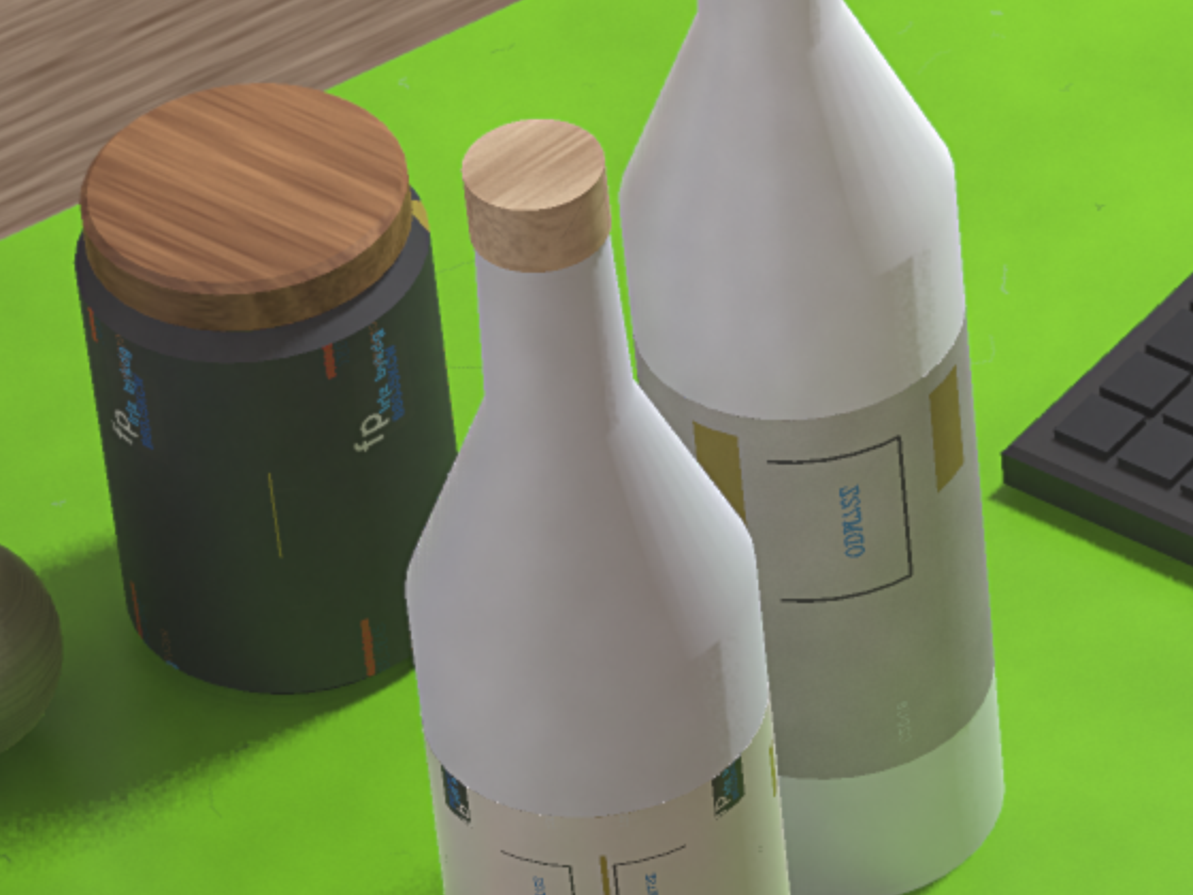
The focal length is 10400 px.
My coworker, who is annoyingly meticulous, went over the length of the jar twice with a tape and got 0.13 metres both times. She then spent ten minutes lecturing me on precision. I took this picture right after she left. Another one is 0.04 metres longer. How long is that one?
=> 0.17 metres.
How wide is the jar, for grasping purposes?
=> 0.07 metres.
